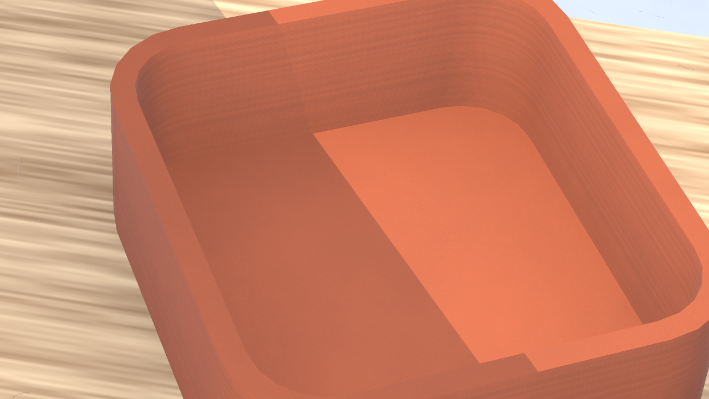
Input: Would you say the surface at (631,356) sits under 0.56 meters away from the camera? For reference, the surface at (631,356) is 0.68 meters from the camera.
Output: nope
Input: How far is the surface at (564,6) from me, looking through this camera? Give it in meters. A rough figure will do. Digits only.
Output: 2.36
